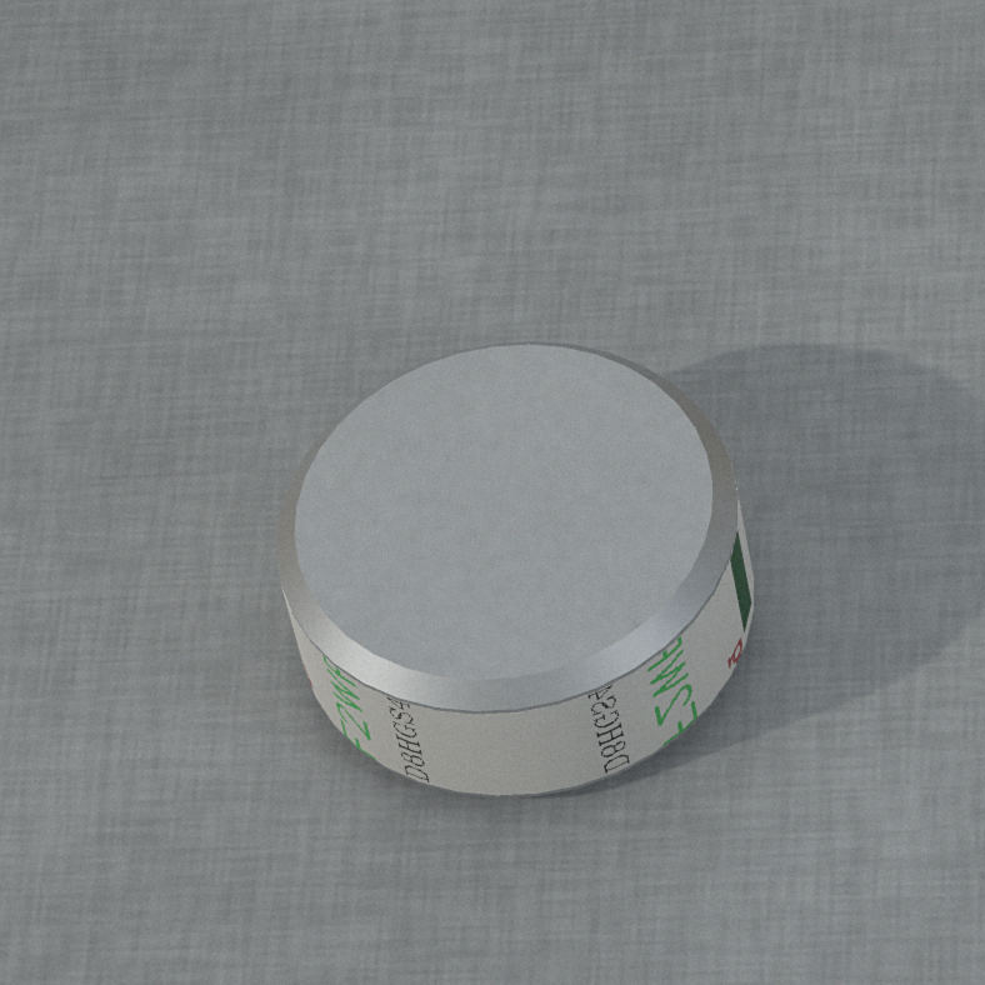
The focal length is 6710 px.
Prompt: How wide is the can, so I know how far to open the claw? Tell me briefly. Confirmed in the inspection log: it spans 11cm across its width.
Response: 11cm

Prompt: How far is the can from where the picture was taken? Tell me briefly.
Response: The camera is 159cm from the can.

